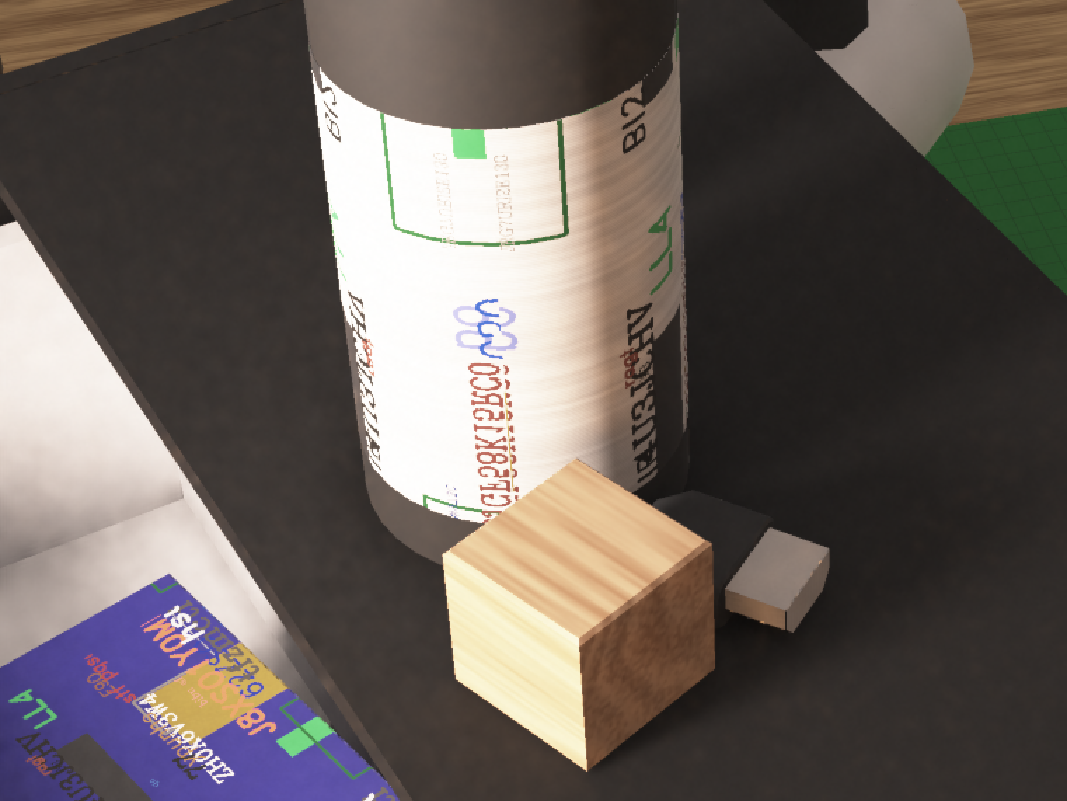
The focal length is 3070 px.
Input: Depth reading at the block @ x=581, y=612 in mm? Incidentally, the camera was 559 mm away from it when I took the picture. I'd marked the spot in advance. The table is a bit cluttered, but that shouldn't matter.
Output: 559
